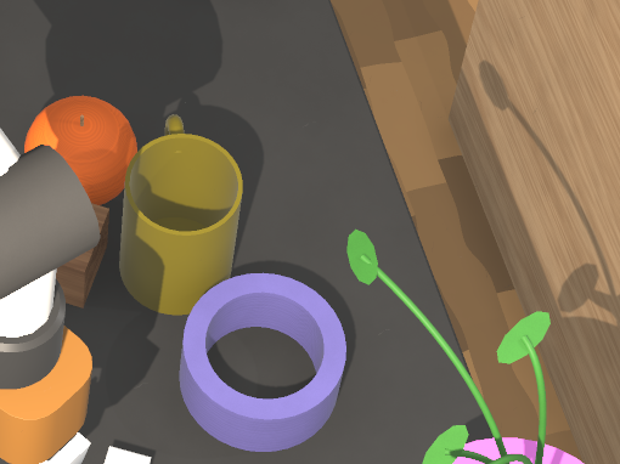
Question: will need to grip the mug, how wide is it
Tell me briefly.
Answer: The span of the mug from edge to edge is 0.07 m.

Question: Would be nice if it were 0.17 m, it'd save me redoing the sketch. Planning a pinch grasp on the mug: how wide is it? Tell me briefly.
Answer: The physical width of the mug comes out to 0.07 m.

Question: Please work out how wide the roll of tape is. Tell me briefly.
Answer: The roll of tape has a width of 0.1 m.

